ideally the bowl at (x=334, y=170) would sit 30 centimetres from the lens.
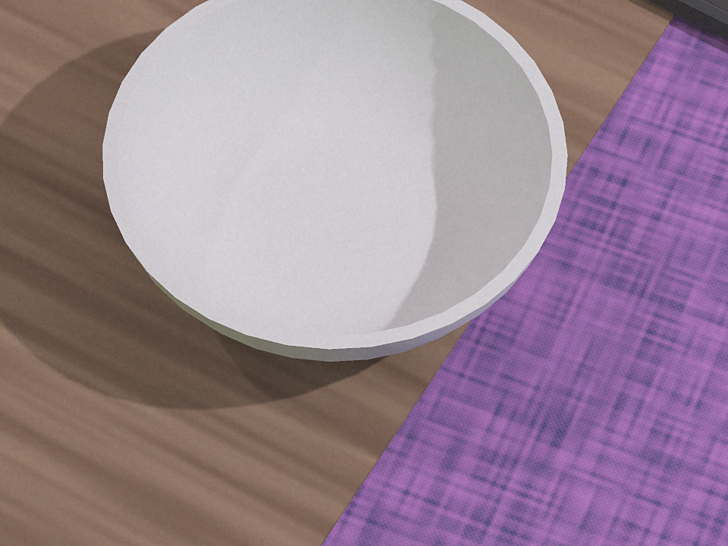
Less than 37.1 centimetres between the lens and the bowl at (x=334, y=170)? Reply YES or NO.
NO
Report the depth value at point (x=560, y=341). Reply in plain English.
About 53.4 centimetres.
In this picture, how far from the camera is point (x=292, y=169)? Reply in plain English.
Its depth is about 55.1 centimetres.
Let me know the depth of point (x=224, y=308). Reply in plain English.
I'd say 52.4 centimetres.
